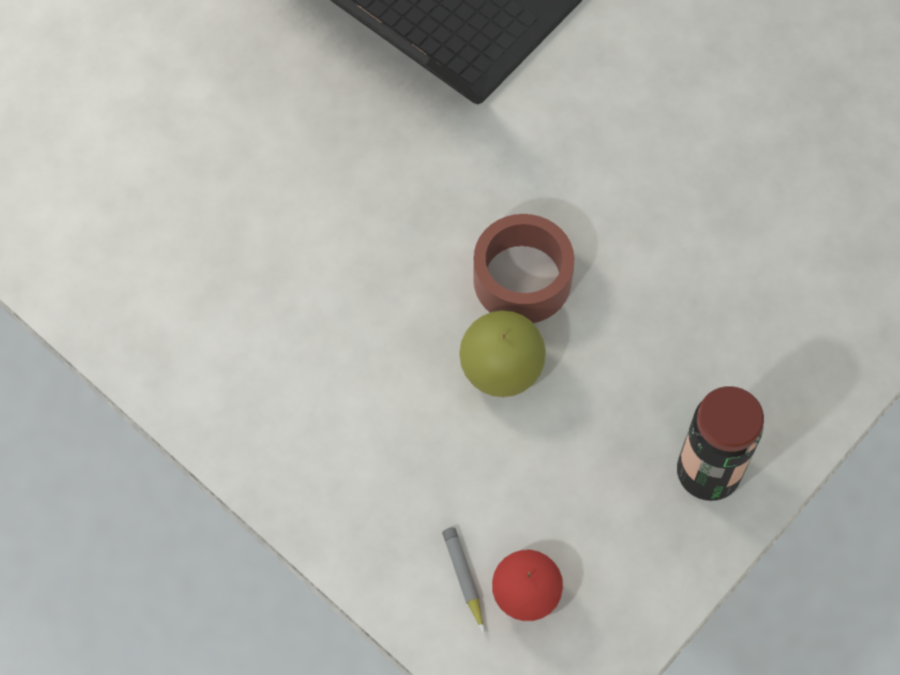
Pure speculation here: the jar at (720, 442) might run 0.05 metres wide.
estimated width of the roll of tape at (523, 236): 0.1 metres
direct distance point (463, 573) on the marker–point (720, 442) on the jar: 0.27 metres
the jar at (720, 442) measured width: 0.06 metres
